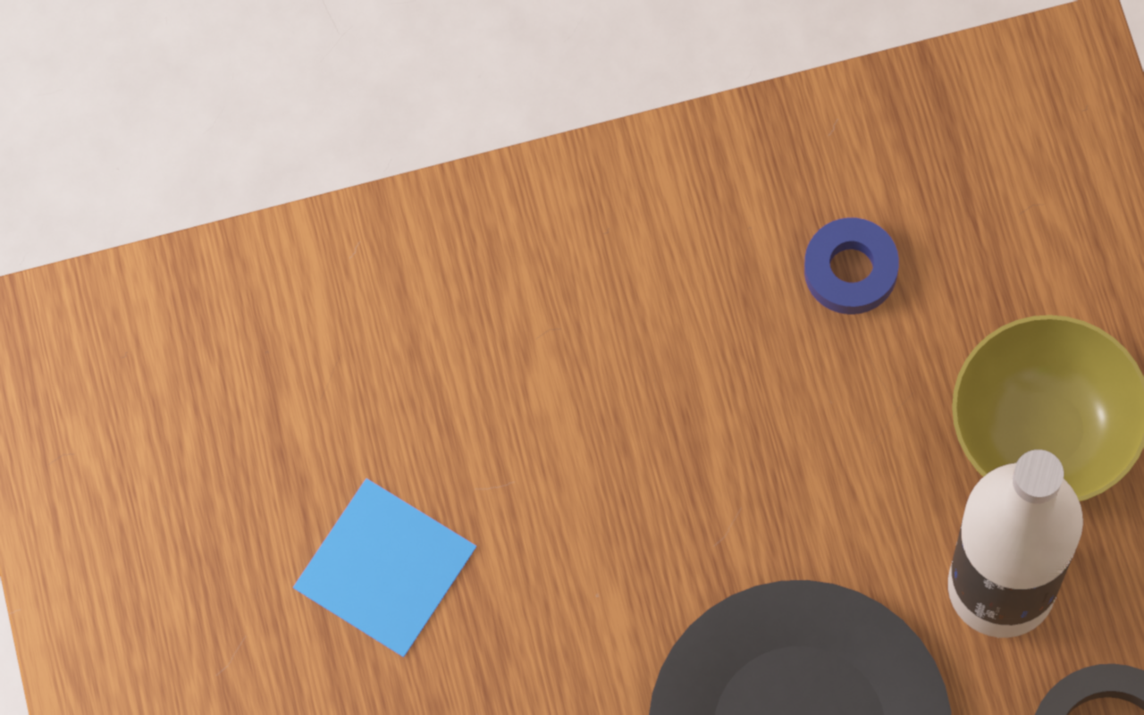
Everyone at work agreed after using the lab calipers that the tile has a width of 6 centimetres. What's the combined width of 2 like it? 12 centimetres.
